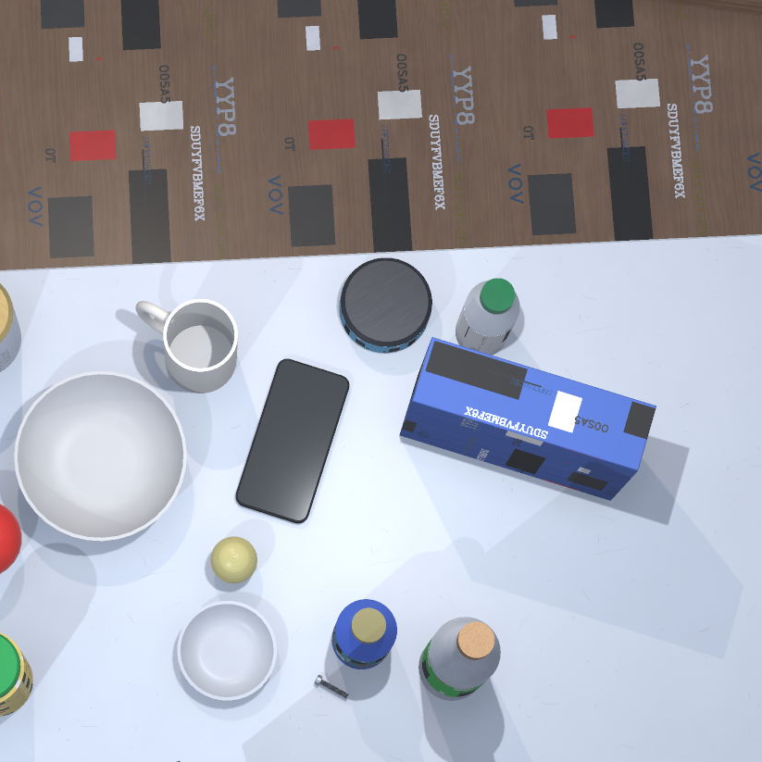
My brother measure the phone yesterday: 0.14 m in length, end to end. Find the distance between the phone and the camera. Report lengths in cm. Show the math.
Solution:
Actual size = 14.0 cm (as stated)
Opposite edges: (269, 513), (315, 368)
Size in pixels = sqrt((315 - 269)^2 + (513 - 368)^2) = 152 px
Focal length ≈ 2670 px
Depth = focal length * actual size / size in pixels = 2670 * 14.0 / 152 = 245.9 cm
